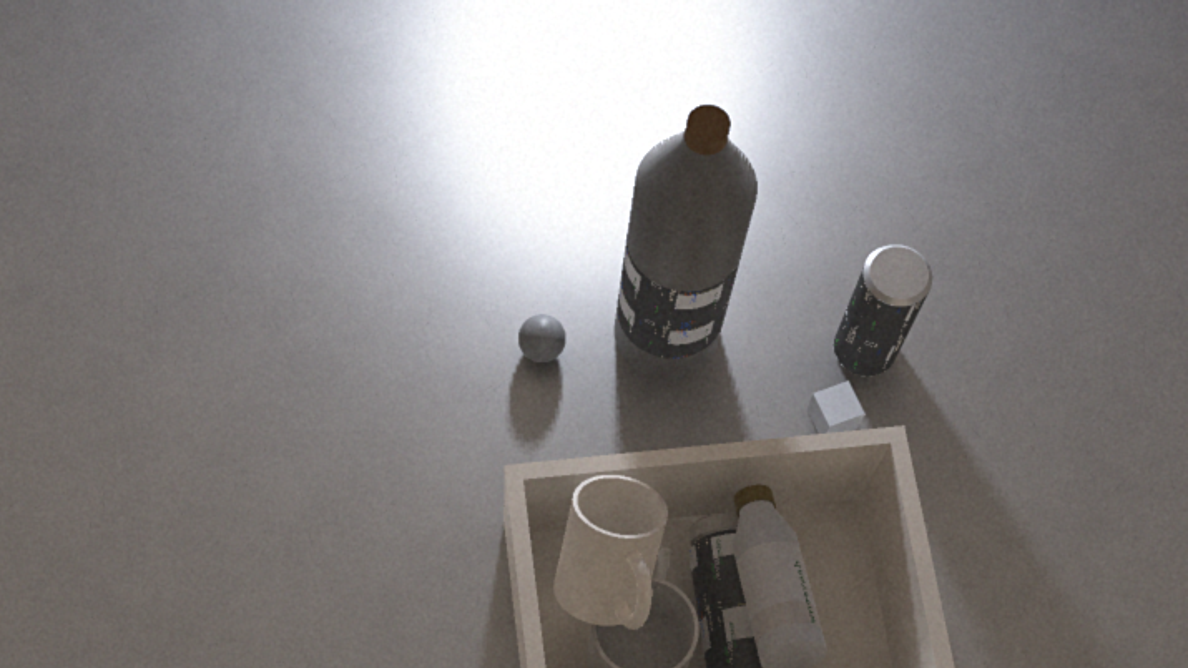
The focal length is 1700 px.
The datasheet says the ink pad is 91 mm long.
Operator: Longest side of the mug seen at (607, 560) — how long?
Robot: About 106 mm
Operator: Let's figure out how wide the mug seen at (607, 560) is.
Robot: About 65 mm
